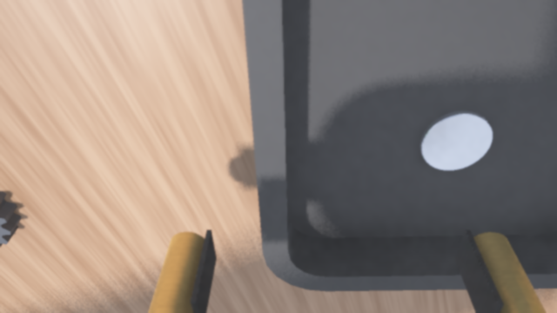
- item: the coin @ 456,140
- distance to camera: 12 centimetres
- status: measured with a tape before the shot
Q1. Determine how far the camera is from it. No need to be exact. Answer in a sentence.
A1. I'll go with the given 12 centimetres.

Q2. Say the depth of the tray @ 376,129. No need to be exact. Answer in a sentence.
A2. That's 12 centimetres.

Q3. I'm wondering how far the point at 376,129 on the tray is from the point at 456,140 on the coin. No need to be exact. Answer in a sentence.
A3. I get 2 centimetres.

